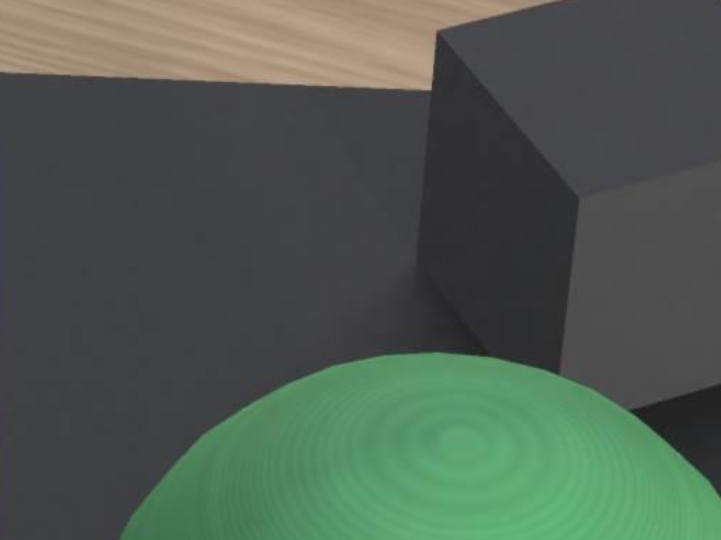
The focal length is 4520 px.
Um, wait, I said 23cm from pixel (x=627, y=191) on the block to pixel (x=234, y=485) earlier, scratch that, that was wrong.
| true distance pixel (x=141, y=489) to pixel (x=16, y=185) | 5cm |
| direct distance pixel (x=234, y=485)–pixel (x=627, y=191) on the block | 8cm |
